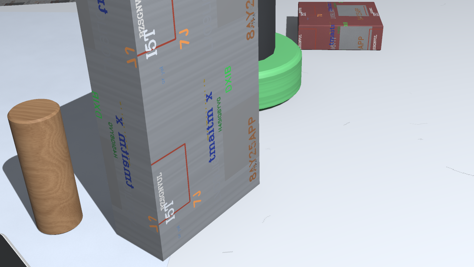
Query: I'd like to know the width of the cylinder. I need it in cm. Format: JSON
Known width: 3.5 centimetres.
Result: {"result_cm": 3.5}
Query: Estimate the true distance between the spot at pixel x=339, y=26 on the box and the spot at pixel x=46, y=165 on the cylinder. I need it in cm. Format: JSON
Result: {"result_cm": 44.7}
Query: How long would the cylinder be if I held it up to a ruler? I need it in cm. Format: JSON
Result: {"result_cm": 10.6}
